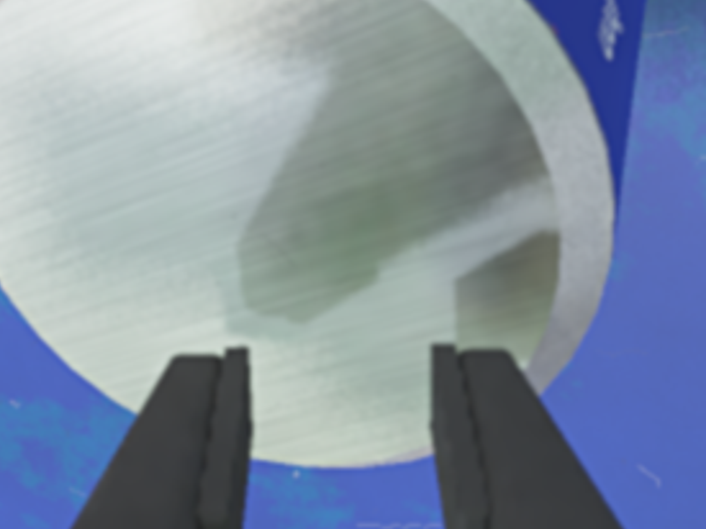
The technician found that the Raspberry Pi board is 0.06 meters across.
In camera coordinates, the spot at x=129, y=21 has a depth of 0.1 meters.
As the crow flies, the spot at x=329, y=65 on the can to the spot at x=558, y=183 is 0.02 meters.
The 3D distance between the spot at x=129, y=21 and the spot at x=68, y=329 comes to 0.04 meters.
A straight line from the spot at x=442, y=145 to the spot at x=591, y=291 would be 0.02 meters long.
